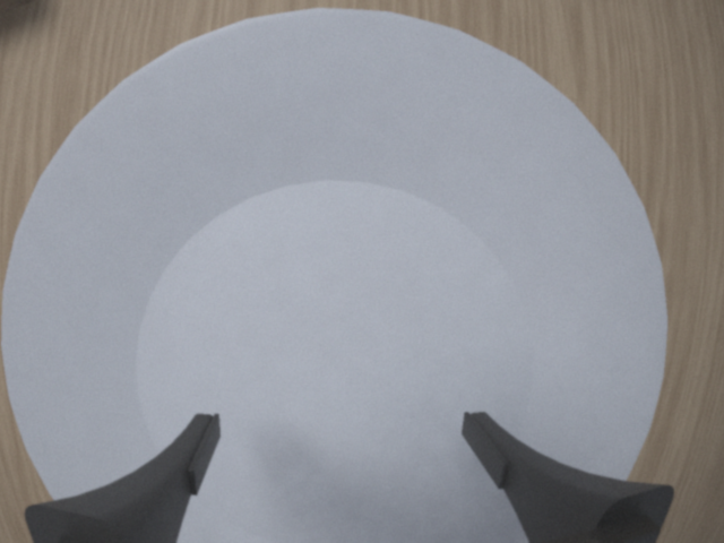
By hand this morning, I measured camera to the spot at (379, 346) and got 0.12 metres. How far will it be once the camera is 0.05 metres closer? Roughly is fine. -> 0.07 metres
